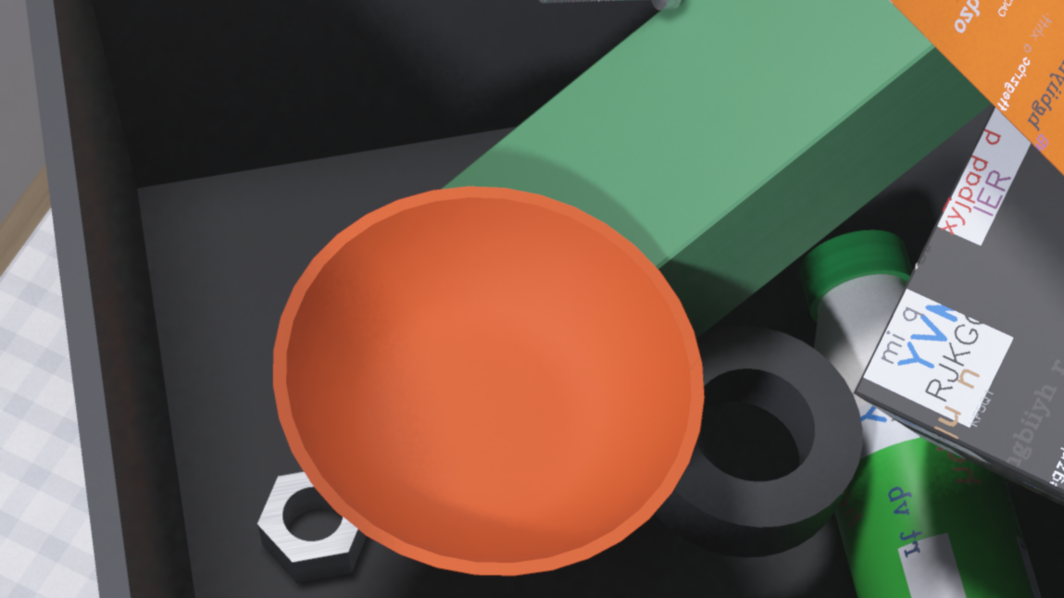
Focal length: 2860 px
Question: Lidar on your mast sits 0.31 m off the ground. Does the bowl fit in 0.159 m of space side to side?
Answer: Yes

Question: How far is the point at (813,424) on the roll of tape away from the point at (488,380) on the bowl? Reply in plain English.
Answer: A string stretched from the point at (813,424) on the roll of tape to the point at (488,380) on the bowl would measure 0.092 m.

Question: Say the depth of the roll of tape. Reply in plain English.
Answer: The roll of tape sits 0.727 m from the camera.

